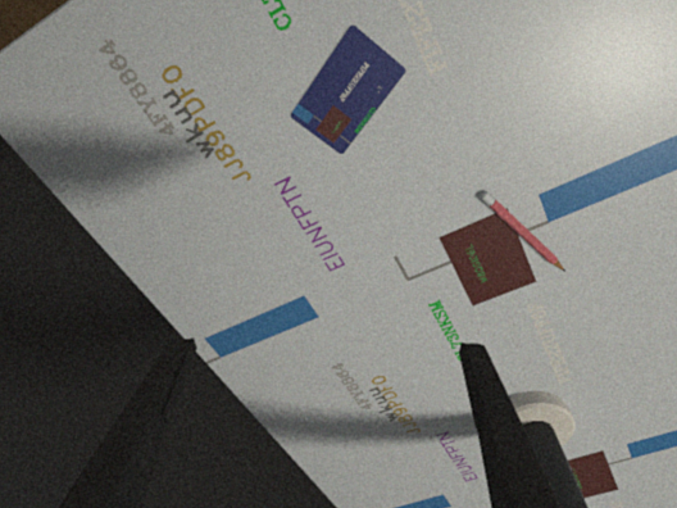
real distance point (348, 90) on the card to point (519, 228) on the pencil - 0.194 m
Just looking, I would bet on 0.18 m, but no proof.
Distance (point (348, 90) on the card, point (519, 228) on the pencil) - 0.194 m
